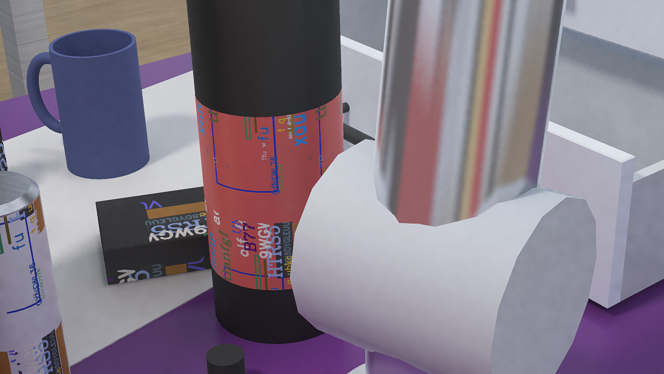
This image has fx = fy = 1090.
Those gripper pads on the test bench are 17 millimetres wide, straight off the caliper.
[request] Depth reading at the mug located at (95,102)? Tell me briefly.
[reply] In camera coordinates, the mug located at (95,102) has a depth of 869 millimetres.
